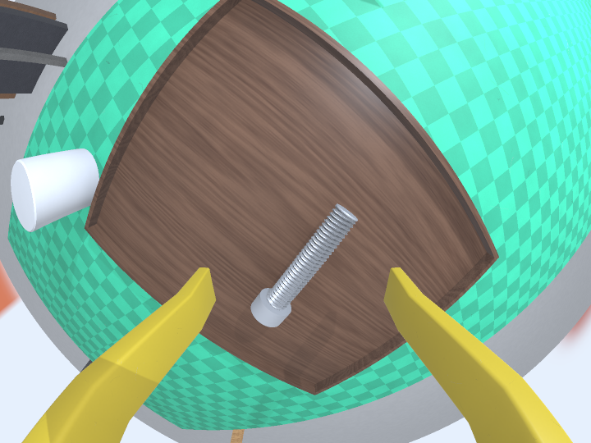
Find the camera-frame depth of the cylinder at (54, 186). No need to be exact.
Somewhere near 9 centimetres.
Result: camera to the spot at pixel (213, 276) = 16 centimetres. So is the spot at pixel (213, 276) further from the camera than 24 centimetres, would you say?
No
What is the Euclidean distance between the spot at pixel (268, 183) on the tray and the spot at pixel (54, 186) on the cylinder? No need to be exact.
Straight line: 15 centimetres.
